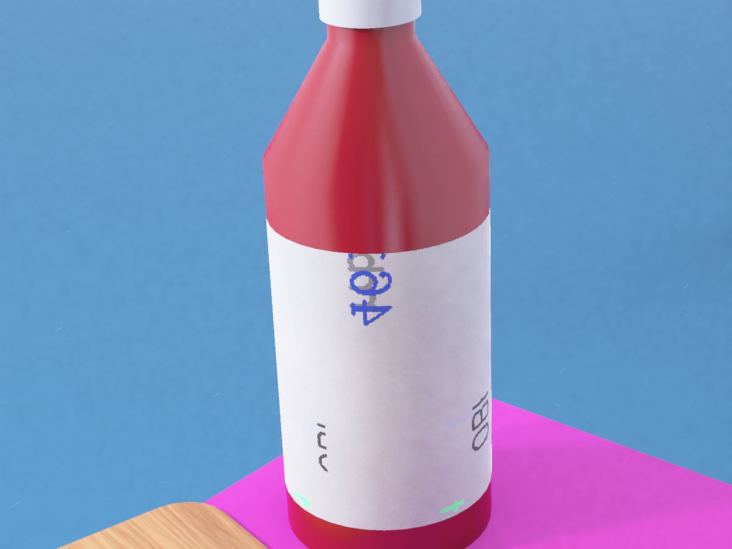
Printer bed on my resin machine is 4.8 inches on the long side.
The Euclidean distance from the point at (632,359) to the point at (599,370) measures 2.3 inches.
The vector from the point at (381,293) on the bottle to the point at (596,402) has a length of 62.2 inches.
